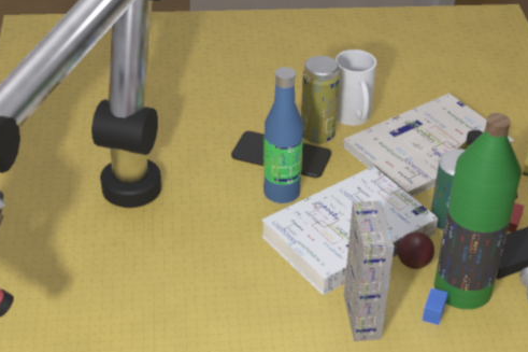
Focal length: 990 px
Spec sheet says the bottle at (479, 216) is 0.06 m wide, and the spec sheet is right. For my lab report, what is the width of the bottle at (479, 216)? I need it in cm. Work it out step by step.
Physical span = 6.0 cm (given)
Answer: 6.0 cm
